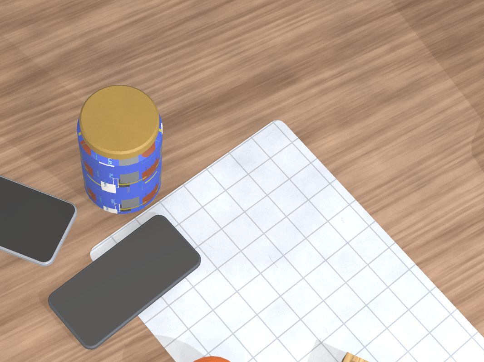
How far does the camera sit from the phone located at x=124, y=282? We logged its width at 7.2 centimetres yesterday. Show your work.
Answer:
Real size = 7.2 cm (as stated)
Edges: (103, 254), (146, 308)
Size in the image = √((146 − 103)² + (308 − 254)²) = 69 px
Focal length ≈ 1000 px
Depth = focal length × real size / size in the image = 1000 × 7.2 / 69 = 104.3 cm
